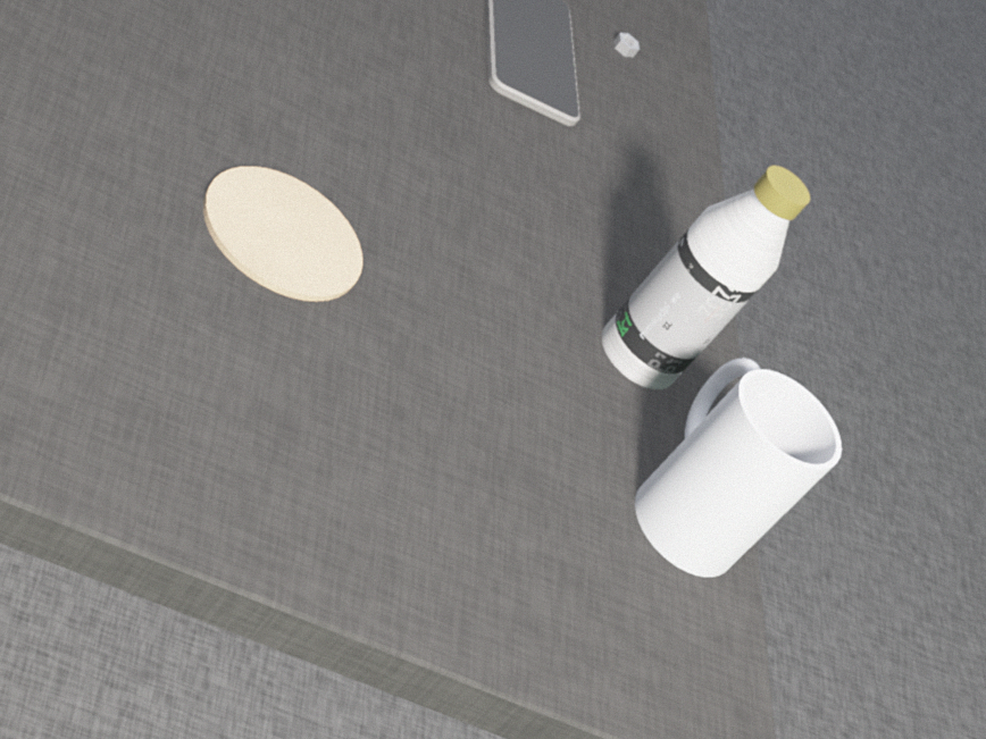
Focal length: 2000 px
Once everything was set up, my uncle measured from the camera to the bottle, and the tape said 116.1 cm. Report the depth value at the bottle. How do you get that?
Depth = 116.1 cm (as stated)
No estimate is needed, so the answer is 116.1 cm.
